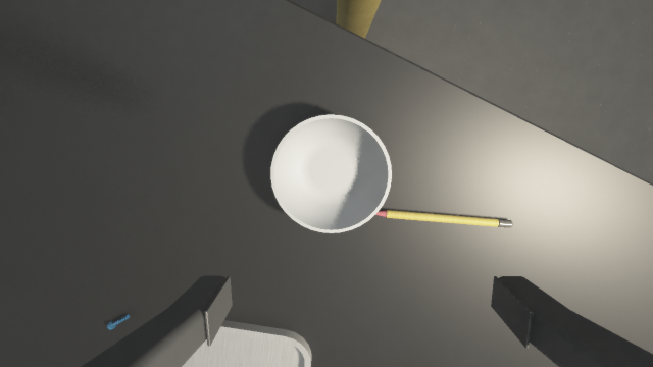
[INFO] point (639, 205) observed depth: 30.9 centimeters
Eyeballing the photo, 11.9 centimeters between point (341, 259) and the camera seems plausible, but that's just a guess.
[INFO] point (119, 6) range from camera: 28.2 centimeters
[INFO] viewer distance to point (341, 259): 33 centimeters
